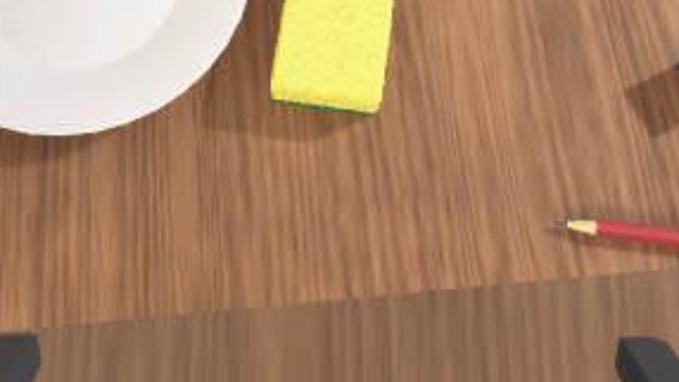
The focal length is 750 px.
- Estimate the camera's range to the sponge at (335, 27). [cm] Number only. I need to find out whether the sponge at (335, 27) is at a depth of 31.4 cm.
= 38.4
